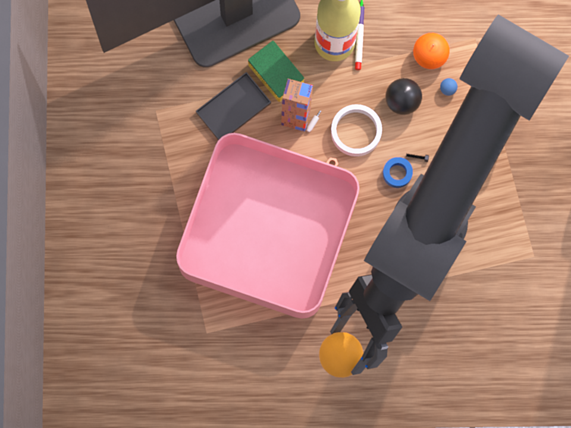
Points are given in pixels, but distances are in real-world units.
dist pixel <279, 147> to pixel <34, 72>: 0.46 metres
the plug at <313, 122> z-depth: 3.08 metres
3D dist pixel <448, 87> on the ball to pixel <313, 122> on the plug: 0.26 metres
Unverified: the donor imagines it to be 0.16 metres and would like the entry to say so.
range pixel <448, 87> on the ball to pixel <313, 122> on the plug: 0.26 metres
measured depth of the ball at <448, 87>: 3.08 metres
